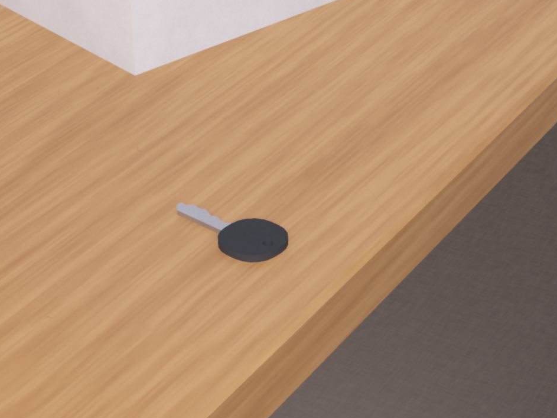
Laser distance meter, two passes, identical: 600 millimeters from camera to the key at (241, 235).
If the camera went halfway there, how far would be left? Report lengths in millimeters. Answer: 300 millimeters.
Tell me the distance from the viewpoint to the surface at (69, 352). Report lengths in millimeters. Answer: 540 millimeters.
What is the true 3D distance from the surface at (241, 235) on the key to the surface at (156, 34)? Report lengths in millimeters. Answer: 164 millimeters.
